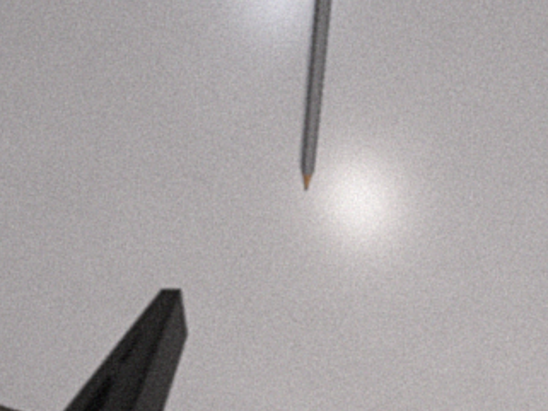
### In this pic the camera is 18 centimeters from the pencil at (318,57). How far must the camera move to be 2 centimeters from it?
That would be 16 centimeters.

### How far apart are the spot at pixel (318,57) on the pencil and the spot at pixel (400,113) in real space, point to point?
From the spot at pixel (318,57) on the pencil to the spot at pixel (400,113) it is 4.8 centimeters.

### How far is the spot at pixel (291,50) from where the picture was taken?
The depth of the spot at pixel (291,50) is 18.5 centimeters.

